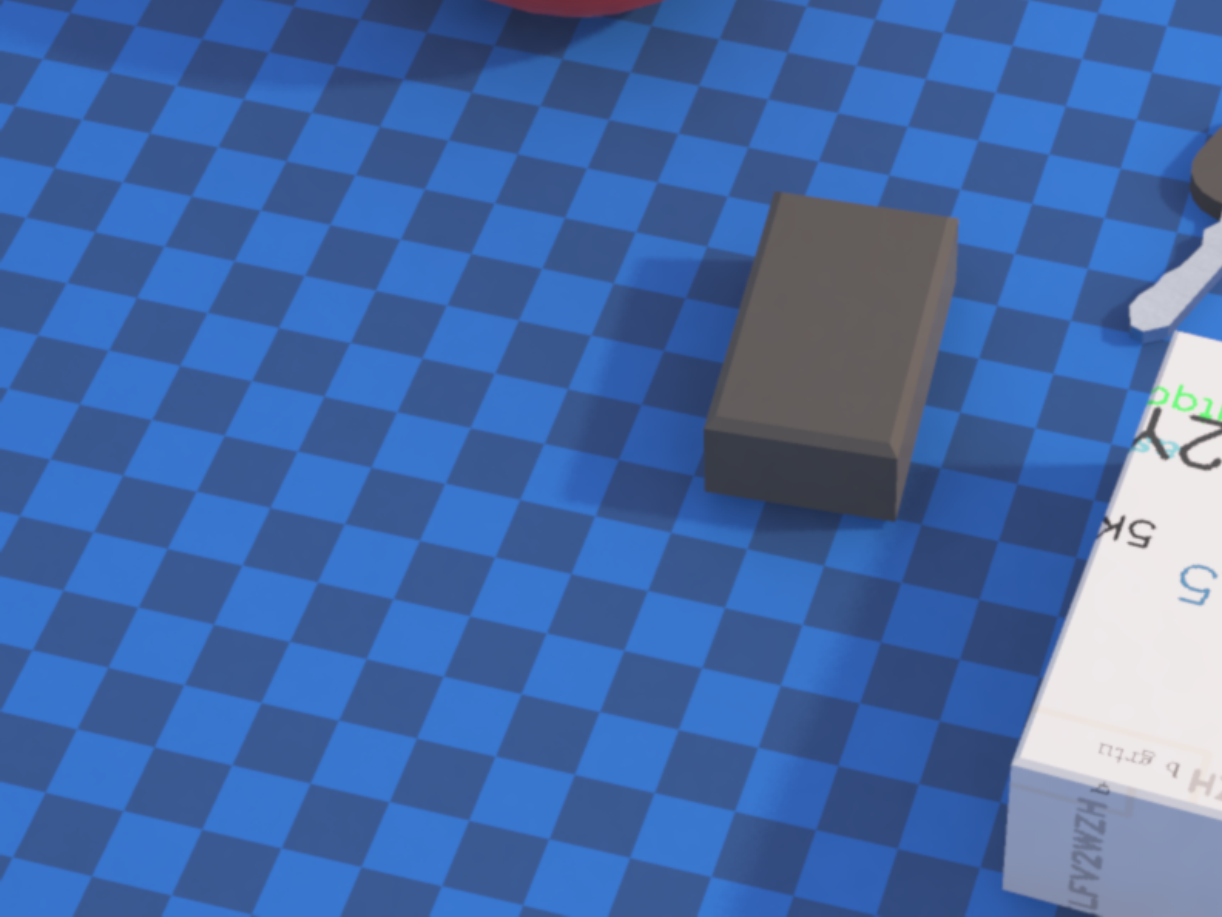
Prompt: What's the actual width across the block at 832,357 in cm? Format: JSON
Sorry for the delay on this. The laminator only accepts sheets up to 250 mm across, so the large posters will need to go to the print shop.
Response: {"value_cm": 2.7}

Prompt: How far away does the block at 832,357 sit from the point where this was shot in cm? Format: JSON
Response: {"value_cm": 56.8}

